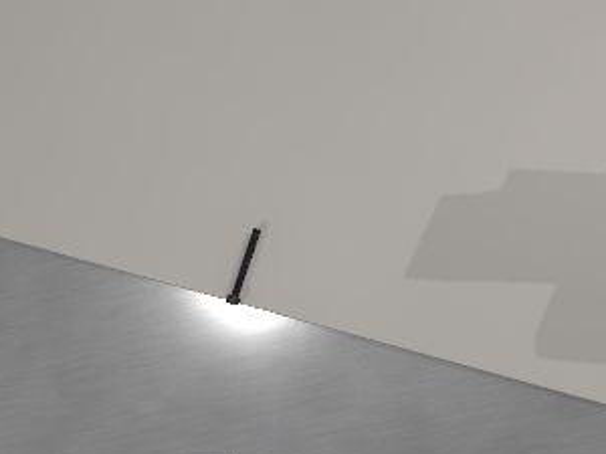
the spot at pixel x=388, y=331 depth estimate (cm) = 20
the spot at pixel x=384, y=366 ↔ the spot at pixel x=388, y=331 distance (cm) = 1
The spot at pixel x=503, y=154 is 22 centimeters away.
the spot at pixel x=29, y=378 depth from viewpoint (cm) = 19
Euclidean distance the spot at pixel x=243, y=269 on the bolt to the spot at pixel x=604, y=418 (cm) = 12
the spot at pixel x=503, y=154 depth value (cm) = 22
